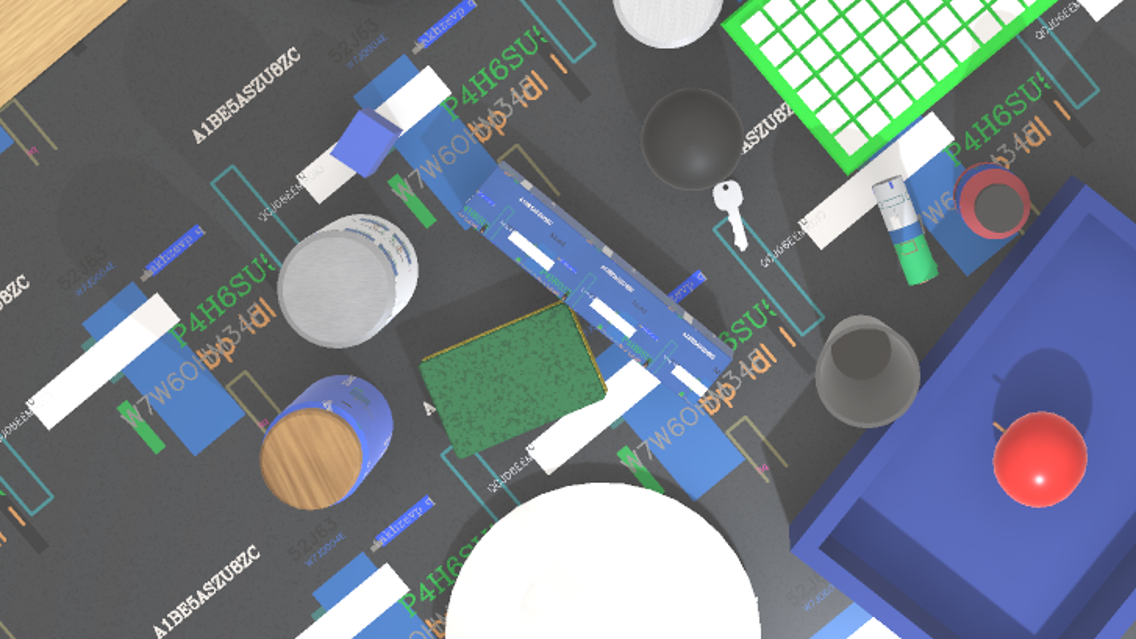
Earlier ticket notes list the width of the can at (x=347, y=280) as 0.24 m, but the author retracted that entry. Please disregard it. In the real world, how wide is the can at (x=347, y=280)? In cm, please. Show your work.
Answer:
Distance ≈ 160.2 cm
Edge pixels: (307, 239), (389, 321)
Apparent size = √((389 - 307)² + (321 - 239)²) = 116 px
Focal length ≈ 2580 px
True size = distance · apparent size / focal length = 160.2 · 116 / 2580 = 7.2 cm
